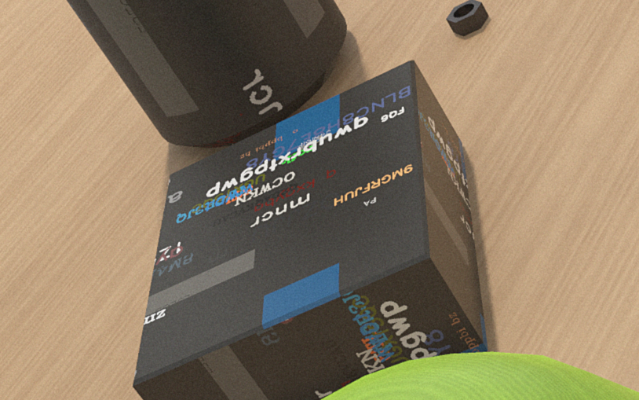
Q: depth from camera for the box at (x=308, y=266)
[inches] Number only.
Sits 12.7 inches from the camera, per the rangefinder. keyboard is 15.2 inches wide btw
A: 12.7
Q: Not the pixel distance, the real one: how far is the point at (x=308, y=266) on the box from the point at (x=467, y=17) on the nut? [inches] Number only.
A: 5.2
